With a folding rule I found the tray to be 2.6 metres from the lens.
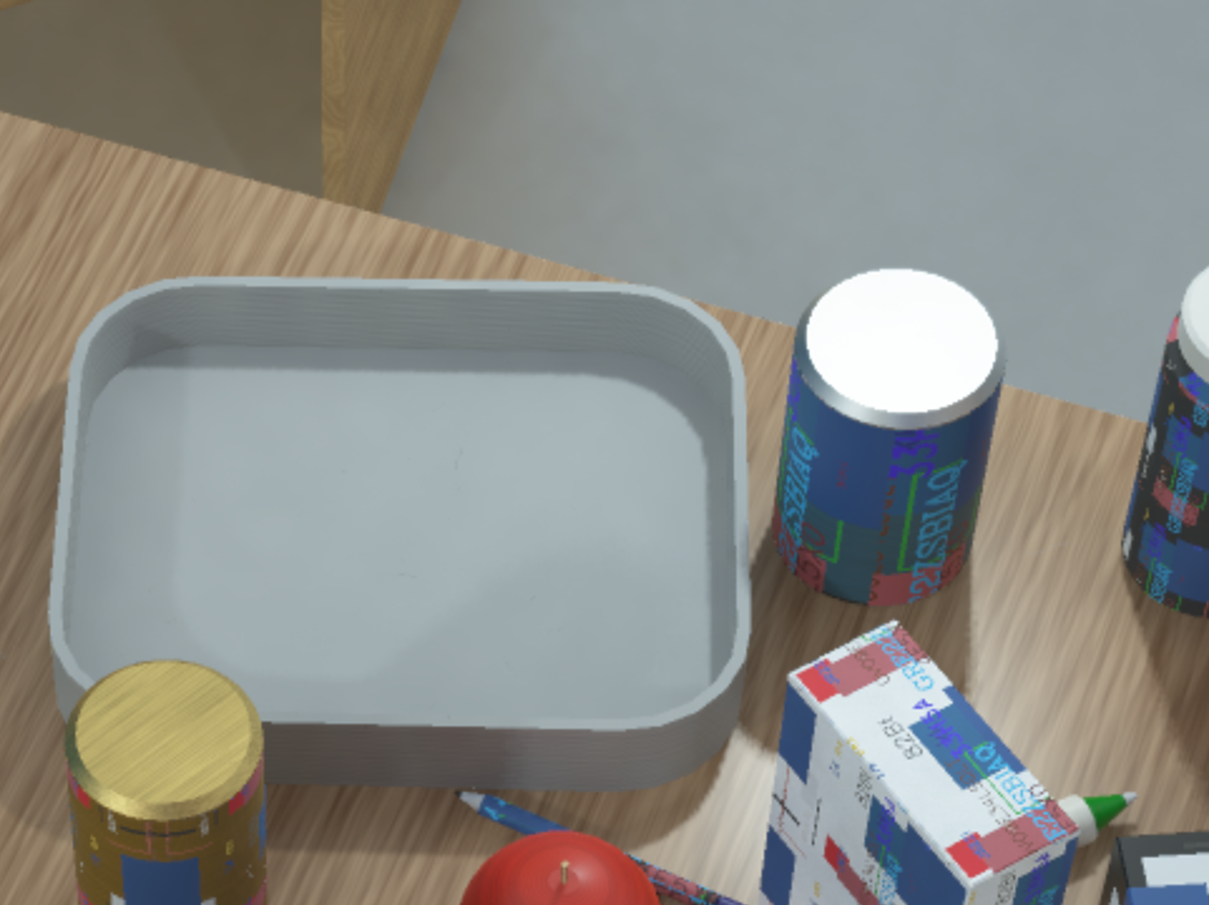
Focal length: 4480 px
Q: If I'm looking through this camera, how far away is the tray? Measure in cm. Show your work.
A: Depth = 260.0 cm, as given
There's nothing to calculate: the depth is 260.0 cm.
